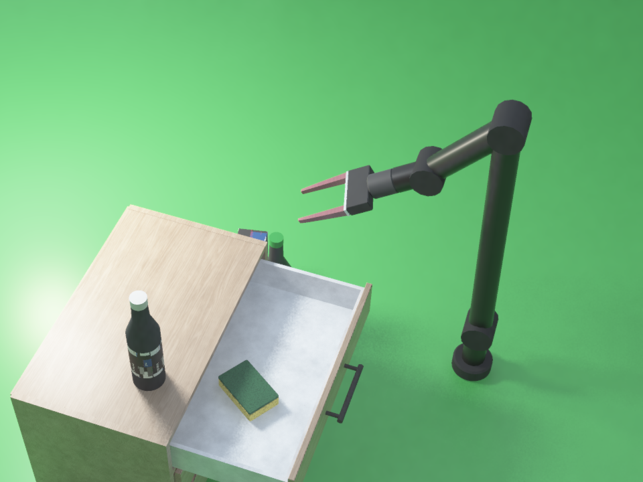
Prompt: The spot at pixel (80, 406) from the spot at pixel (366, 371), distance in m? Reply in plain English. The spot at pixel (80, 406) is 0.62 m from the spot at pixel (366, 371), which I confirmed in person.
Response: I get 0.62 m.

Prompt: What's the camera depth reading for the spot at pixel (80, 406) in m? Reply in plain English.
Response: 1.76 m from the camera.

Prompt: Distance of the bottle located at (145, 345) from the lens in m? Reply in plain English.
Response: The camera is 1.7 m from the bottle located at (145, 345).

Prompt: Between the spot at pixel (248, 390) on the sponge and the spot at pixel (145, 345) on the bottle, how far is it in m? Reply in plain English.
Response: It comes to 0.24 m.

